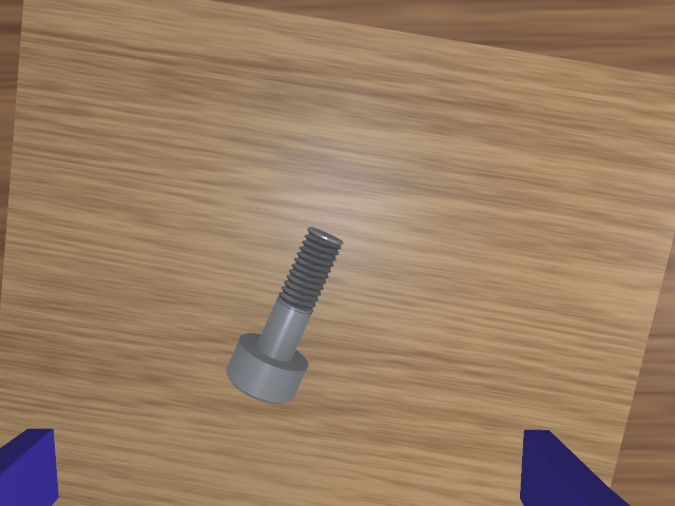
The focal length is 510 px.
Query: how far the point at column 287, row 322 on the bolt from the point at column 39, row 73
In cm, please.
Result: approximately 14.5 cm
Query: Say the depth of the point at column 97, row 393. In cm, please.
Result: approximately 23 cm
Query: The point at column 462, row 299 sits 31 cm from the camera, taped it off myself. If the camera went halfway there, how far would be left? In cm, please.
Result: 15.5 cm
